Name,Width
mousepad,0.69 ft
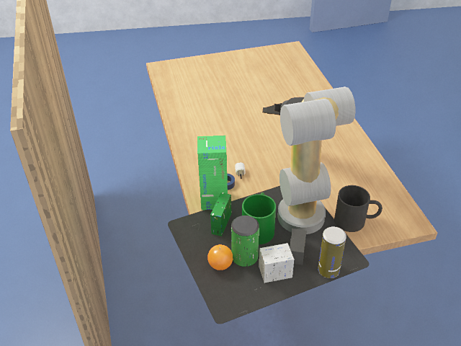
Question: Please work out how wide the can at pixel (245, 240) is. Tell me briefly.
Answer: About 0.2 ft across.

